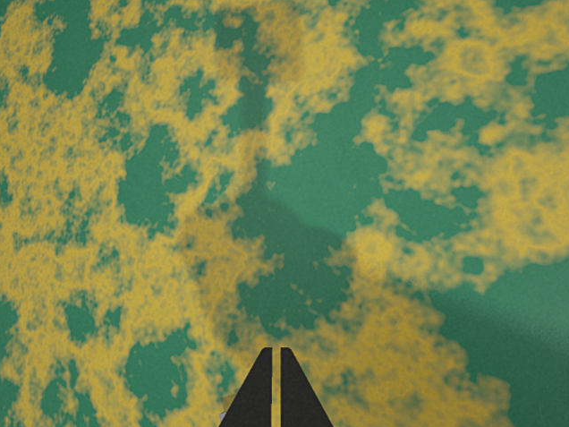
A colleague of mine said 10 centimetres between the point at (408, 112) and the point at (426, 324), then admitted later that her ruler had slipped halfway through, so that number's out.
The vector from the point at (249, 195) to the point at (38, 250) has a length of 21 centimetres.
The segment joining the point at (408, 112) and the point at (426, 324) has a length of 12 centimetres.
